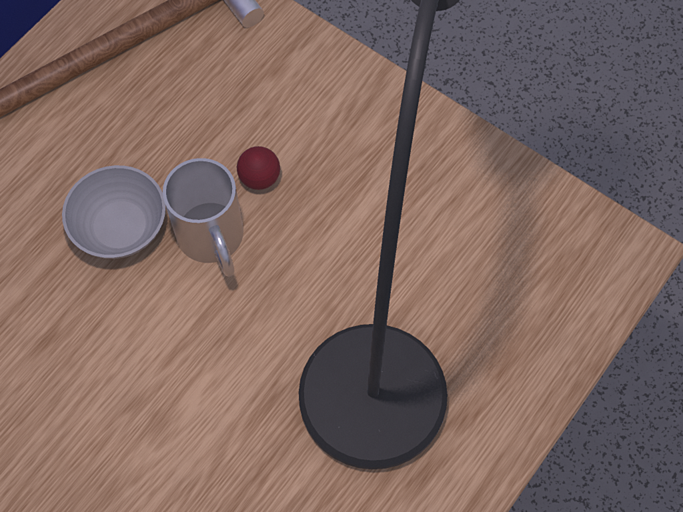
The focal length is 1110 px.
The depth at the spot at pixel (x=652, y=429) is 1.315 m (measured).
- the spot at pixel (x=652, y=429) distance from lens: 1.315 m.
